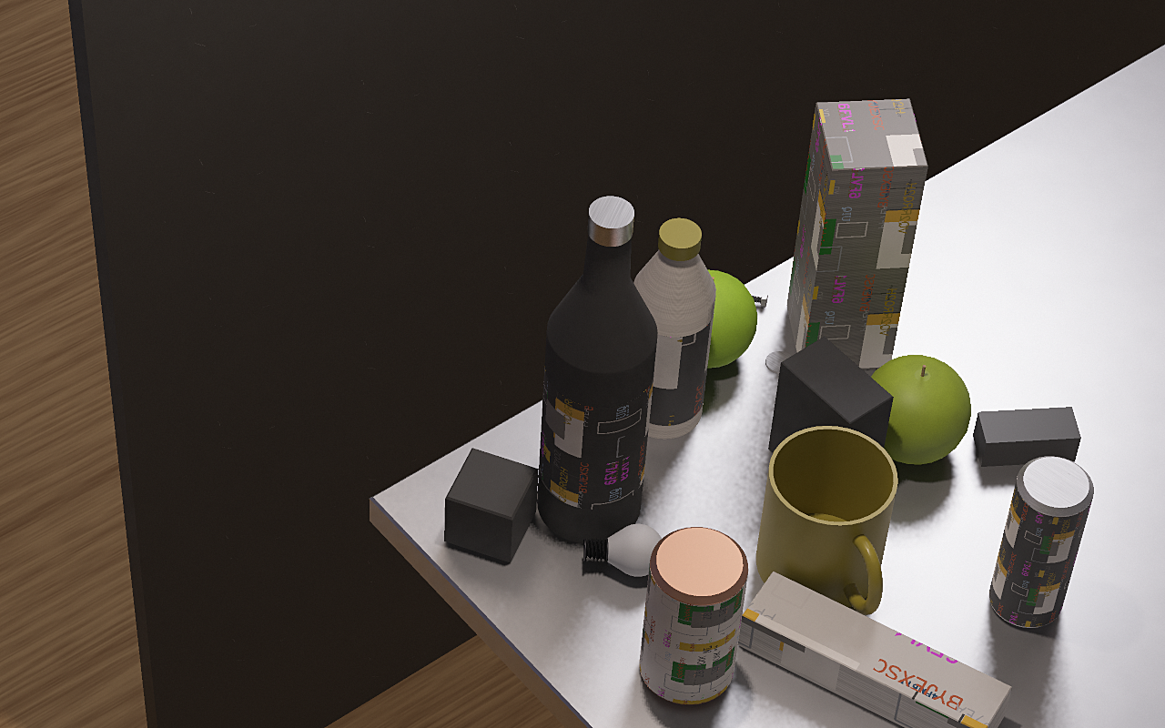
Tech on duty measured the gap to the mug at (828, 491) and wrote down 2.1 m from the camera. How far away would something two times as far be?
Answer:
That comes to 4.2 m.
